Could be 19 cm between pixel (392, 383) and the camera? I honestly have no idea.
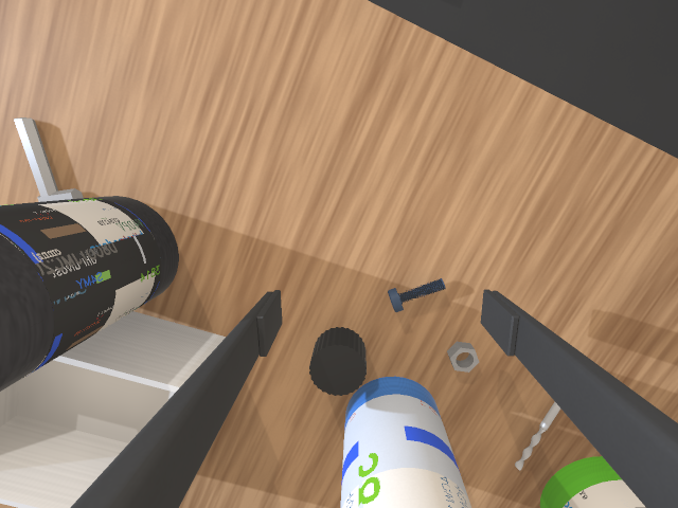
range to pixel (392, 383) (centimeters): 17
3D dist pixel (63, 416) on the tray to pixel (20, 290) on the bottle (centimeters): 14.3
